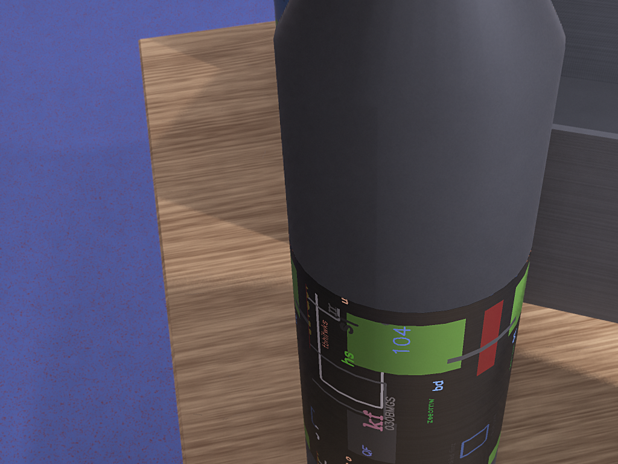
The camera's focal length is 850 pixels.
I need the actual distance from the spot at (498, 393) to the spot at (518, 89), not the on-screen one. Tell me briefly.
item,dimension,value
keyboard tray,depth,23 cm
Measured in 3D, the distance from the spot at (498, 393) to the spot at (518, 89) is 14.2 cm.

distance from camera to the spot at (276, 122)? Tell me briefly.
Relative to the camera, the spot at (276, 122) sits at a depth of 64.6 cm.

